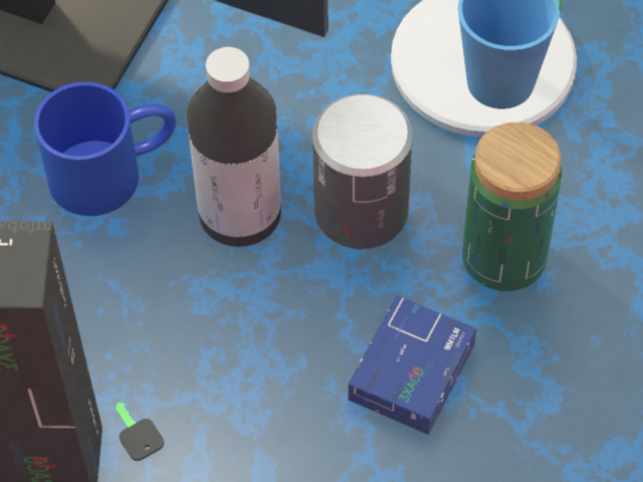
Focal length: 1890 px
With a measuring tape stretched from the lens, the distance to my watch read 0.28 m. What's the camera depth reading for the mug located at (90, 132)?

1.51 m

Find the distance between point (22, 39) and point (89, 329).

0.28 m

